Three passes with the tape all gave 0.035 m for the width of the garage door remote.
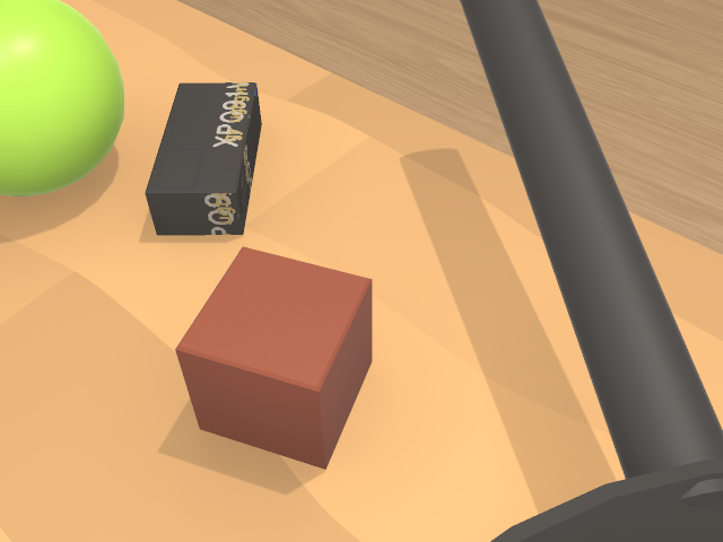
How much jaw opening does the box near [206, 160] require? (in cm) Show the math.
Distance from the camera ~ 26.6 cm
Opposite edges: (158, 150), (254, 166)
Apparent size = sqrt((254 - 158)**2 + (166 - 150)**2) = 97 px
Focal length ~ 760 px
Actual size = distance from the camera * apparent size / focal length = 26.6 * 97 / 760 = 3.4 cm
